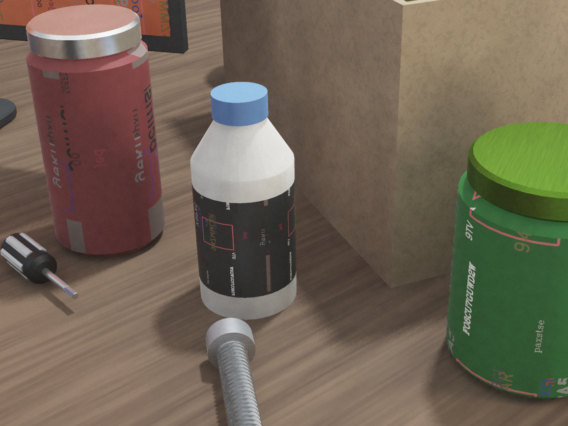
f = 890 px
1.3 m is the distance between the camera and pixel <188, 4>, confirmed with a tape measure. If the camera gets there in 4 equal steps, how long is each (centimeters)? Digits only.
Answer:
32.5
